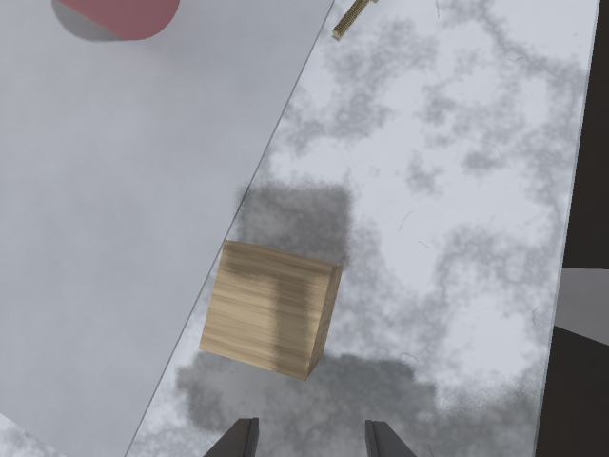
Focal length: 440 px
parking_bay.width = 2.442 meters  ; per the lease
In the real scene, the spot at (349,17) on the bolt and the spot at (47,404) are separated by 0.271 meters, point to point.
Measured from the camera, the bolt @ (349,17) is 0.23 meters away.
